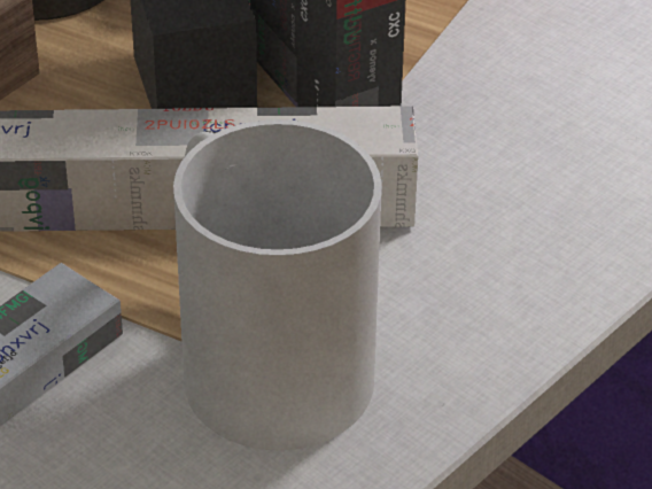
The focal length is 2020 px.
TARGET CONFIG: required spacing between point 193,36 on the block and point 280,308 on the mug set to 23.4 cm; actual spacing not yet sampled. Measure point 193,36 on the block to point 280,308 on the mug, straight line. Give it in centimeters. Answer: About 22.2 cm.
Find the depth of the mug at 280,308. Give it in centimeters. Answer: About 79.6 cm.
